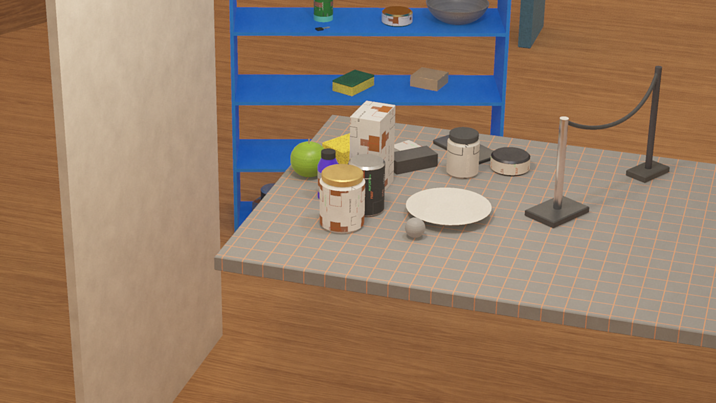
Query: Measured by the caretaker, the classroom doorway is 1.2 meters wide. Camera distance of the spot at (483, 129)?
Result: ~5.24 meters
